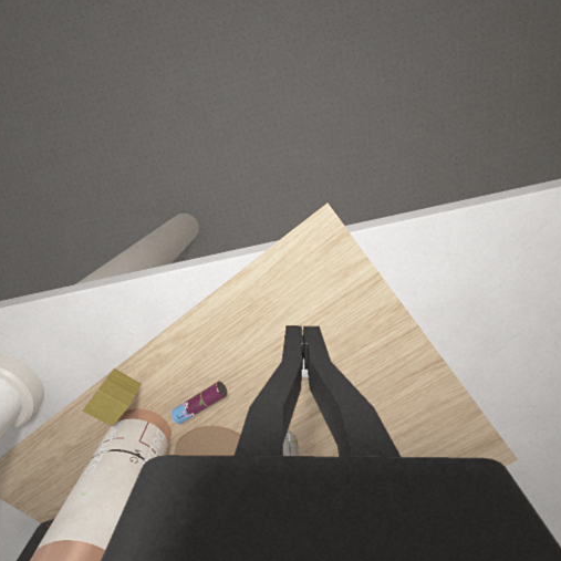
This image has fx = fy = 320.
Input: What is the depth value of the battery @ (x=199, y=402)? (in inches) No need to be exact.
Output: 14 inches.
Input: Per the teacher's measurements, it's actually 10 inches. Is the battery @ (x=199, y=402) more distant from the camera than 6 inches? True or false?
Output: True.
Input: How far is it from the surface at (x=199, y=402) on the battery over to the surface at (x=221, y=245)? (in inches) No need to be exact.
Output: 22 inches.
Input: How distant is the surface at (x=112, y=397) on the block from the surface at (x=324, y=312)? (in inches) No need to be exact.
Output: 7 inches.
